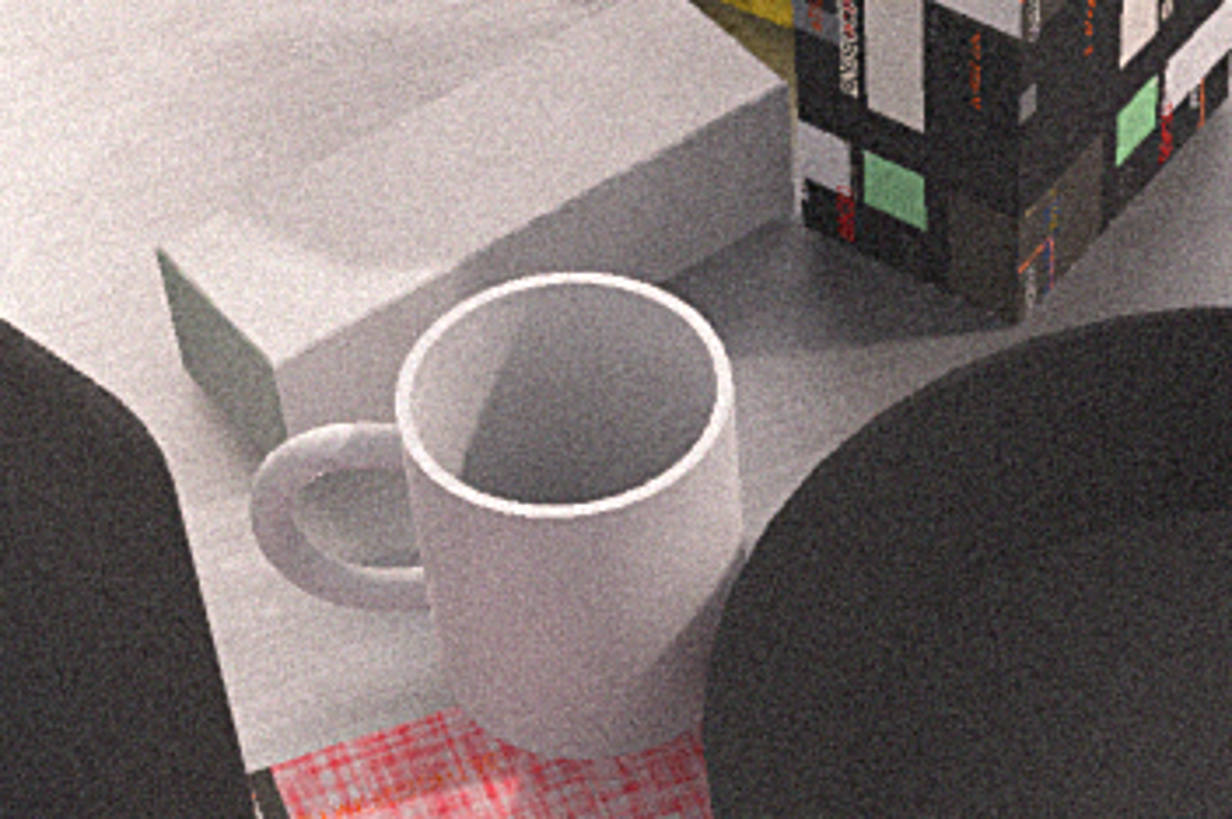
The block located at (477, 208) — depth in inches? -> Roughly 34.9 in
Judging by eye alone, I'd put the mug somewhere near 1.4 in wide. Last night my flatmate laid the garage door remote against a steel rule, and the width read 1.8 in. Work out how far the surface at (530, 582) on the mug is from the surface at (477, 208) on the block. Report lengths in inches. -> Roughly 5.4 in
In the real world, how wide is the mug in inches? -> Roughly 3.5 in
